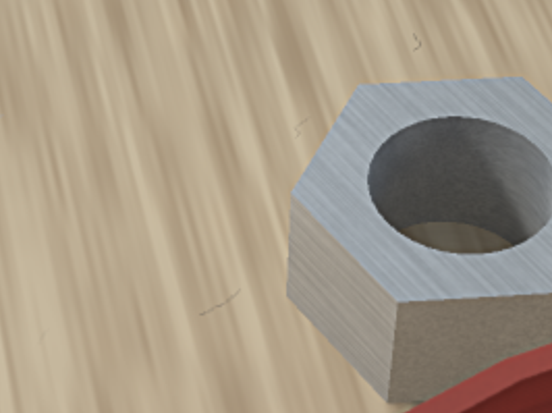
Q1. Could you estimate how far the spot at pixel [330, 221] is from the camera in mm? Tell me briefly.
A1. The spot at pixel [330, 221] sits 260 millimetres from the camera.

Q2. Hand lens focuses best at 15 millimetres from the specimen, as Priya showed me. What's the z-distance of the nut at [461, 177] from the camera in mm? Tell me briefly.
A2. The scene depth at the nut at [461, 177] is 282 millimetres.

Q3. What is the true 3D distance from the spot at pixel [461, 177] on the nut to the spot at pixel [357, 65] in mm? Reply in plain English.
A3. Straight-line distance, the spot at pixel [461, 177] on the nut to the spot at pixel [357, 65]: 35 millimetres.

